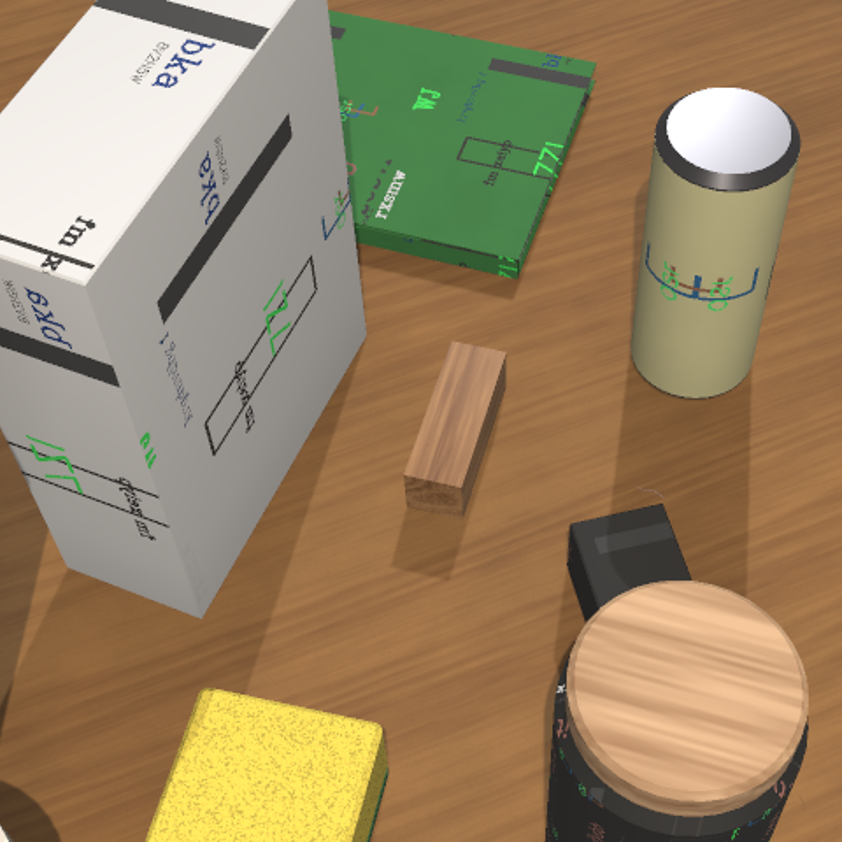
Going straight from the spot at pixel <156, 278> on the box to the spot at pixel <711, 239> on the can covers 210 mm.
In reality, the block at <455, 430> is 27 mm wide.
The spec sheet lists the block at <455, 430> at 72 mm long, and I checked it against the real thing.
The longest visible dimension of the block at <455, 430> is 72 mm.
